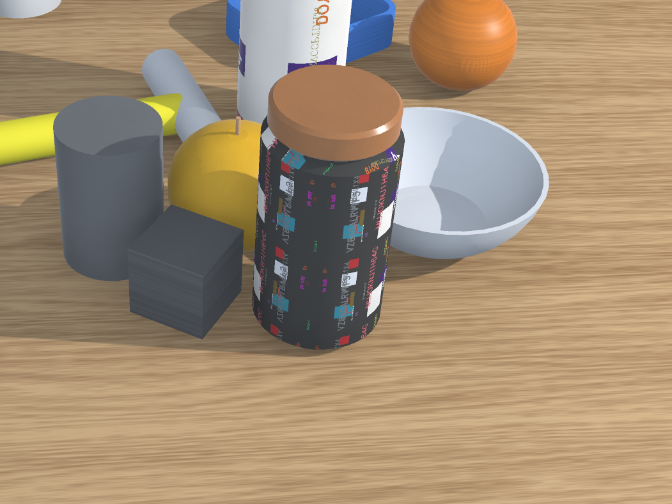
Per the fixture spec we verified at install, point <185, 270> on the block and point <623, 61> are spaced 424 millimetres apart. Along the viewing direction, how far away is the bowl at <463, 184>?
710 millimetres
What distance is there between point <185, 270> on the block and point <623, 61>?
424 millimetres
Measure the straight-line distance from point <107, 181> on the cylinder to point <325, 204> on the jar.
121 millimetres
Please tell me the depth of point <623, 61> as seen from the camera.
859 millimetres
